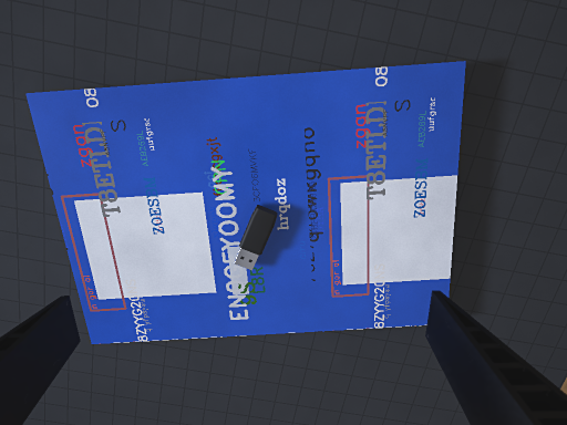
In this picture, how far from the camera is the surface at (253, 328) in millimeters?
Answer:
249
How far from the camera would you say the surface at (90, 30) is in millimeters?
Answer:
207
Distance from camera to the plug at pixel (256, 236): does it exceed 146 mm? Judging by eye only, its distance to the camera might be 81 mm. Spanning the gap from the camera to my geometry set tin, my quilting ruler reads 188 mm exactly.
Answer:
yes
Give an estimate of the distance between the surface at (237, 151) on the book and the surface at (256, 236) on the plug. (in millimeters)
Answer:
50
